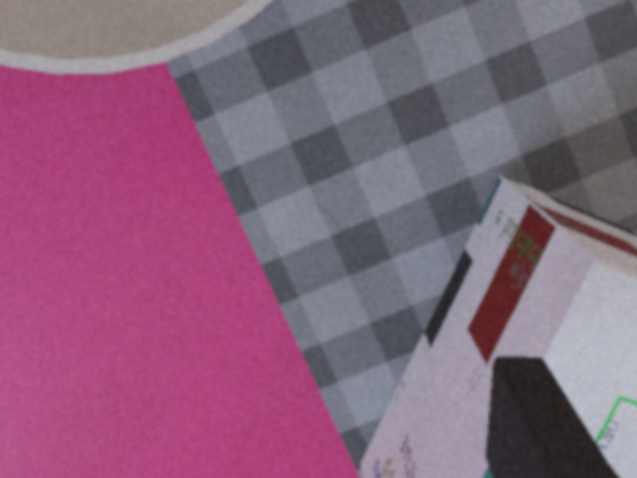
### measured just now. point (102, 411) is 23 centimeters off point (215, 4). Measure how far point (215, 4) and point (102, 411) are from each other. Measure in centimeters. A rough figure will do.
23 centimeters

